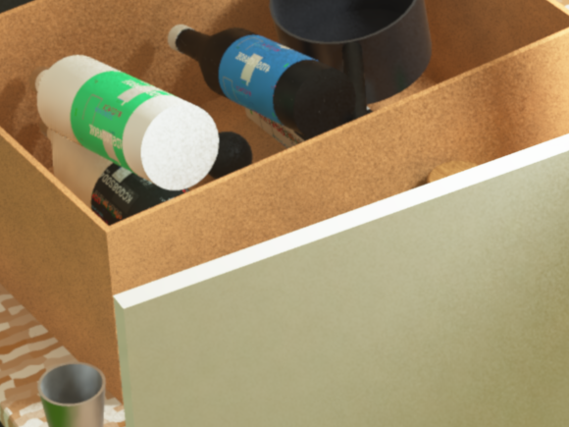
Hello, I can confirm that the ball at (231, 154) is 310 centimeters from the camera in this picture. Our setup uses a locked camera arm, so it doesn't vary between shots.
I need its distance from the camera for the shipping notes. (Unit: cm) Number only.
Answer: 310
